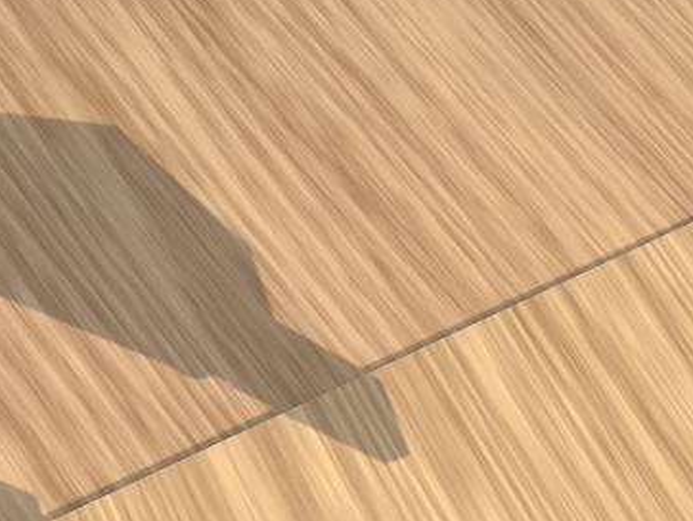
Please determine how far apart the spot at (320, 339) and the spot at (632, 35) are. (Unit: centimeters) 13.3 cm
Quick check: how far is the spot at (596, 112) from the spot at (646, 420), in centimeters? 8.3 cm
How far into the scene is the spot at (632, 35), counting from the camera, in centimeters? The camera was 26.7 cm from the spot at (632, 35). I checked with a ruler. 26.7 cm
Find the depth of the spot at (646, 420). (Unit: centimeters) 20.9 cm
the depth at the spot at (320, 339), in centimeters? 19.9 cm
